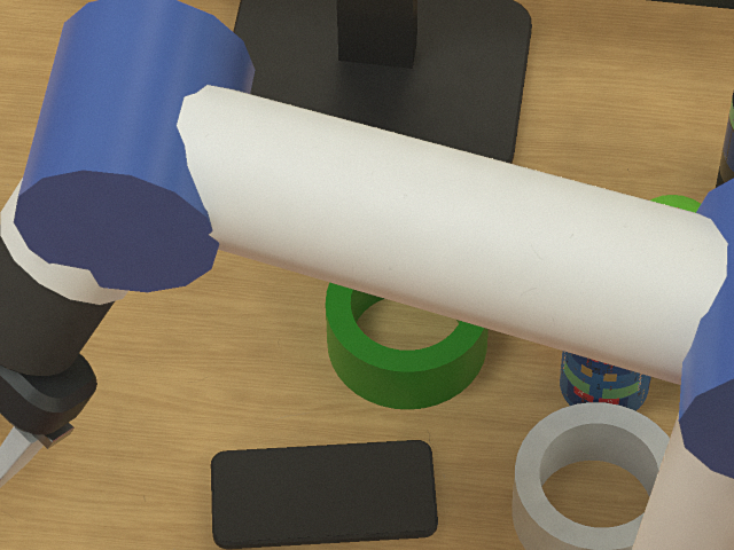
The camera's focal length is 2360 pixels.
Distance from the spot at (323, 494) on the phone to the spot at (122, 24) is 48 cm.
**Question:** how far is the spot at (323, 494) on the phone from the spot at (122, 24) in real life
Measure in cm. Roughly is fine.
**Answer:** 48 cm.

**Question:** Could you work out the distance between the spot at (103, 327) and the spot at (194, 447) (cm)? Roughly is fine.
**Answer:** ~10 cm.

